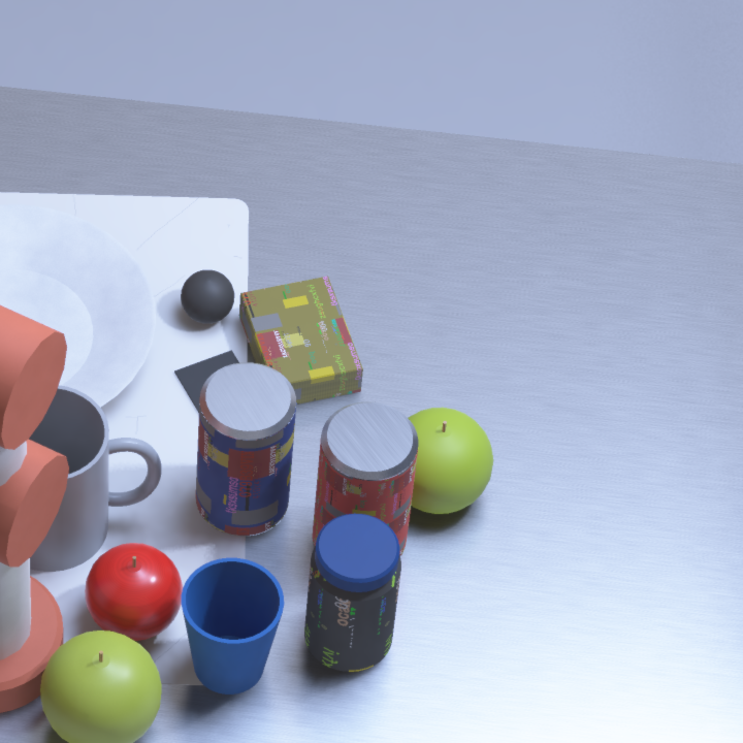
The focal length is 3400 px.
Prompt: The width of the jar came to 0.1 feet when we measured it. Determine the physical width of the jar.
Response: 0.1 feet

